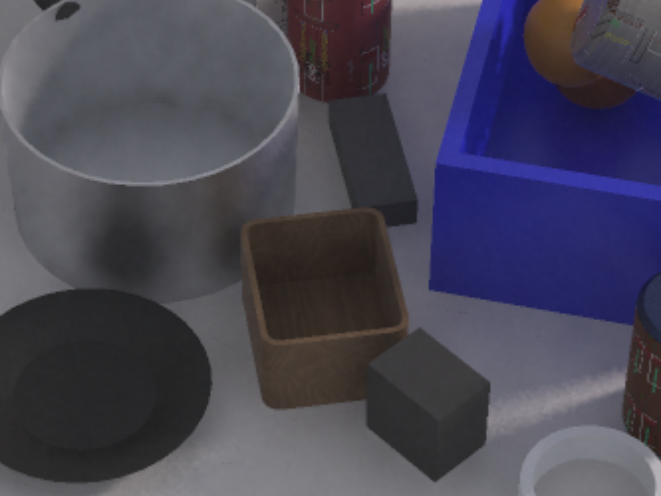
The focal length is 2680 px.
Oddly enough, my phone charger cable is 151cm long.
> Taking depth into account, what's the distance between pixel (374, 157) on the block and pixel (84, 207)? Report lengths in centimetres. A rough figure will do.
~23cm
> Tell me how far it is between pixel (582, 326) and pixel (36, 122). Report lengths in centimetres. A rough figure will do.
~41cm
